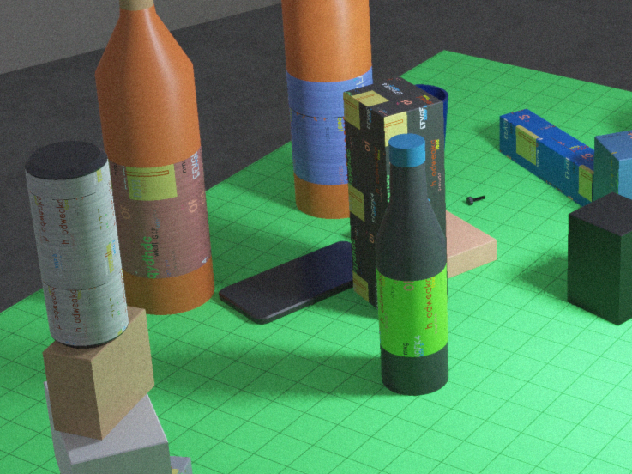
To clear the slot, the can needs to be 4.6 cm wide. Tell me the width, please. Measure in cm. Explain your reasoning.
Distance from the camera ≈ 111.2 cm
Endpoints: (37, 250), (118, 239)
Apparent span = √((118 − 37)² + (250 − 239)²) = 82 px
Focal length ≈ 1680 px
Real span = distance from the camera × apparent span / focal length = 111.2 × 82 / 1680 = 5.4 cm
